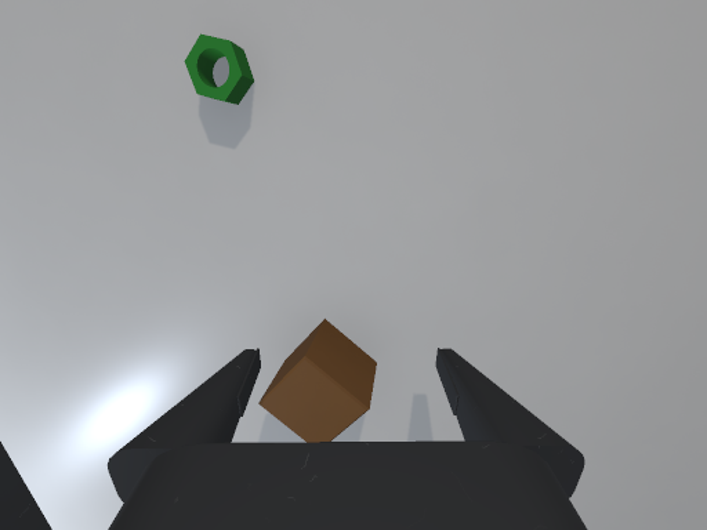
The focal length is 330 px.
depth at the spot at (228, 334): 219 mm.
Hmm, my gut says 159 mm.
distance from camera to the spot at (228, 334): 219 mm.
